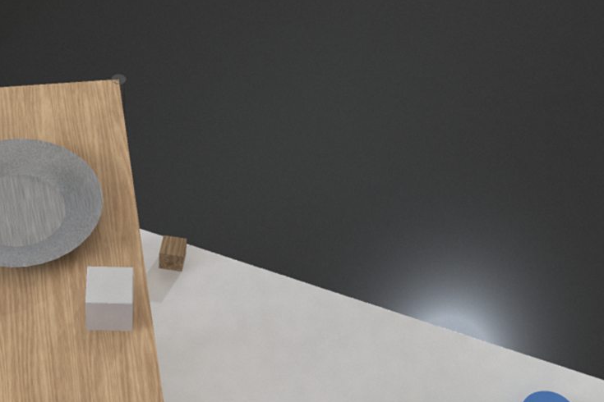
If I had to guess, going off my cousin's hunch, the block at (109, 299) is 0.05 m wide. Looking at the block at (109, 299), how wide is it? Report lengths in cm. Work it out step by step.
Distance from the camera ~ 123.2 cm
Edges: (85, 298), (132, 299)
Apparent span = sqrt((132 - 85)**2 + (299 - 298)**2) = 47 px
Focal length ~ 1550 px
Real span = distance from the camera * apparent span / focal length = 123.2 * 47 / 1550 = 3.7 cm
